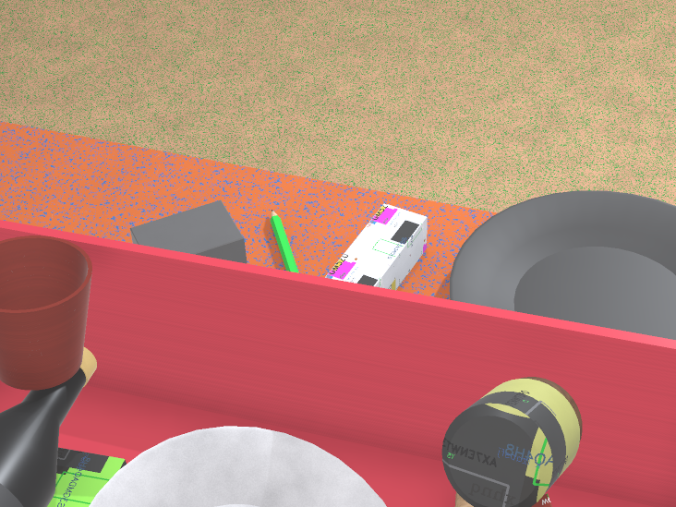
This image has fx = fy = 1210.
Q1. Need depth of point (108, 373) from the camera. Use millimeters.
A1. 982 millimetres

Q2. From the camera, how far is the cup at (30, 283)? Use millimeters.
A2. 866 millimetres

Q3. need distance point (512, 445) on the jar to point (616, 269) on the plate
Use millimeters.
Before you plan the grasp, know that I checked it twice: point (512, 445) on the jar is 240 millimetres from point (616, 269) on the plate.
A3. 240 millimetres

